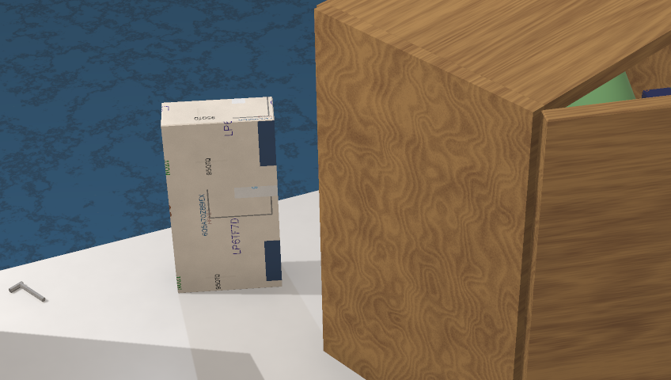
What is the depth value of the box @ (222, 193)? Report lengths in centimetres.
123

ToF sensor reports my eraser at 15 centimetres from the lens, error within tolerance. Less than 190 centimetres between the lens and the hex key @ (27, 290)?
yep

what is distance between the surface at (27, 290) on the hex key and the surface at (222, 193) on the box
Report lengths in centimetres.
21

